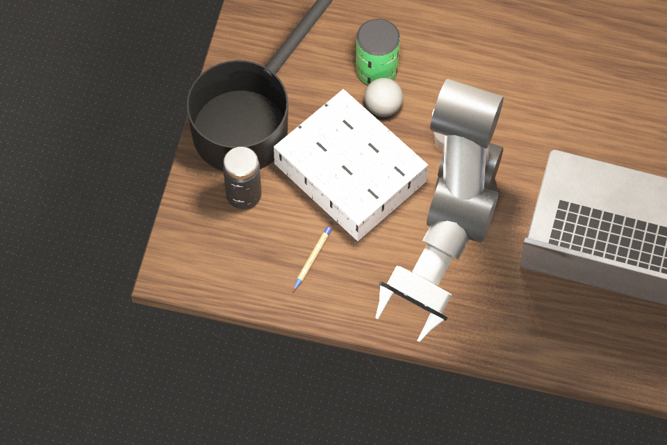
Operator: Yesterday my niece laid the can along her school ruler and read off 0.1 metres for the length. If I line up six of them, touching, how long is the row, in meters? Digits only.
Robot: 0.6
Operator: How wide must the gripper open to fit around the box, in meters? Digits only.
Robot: 0.2
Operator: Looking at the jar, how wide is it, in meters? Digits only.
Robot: 0.06
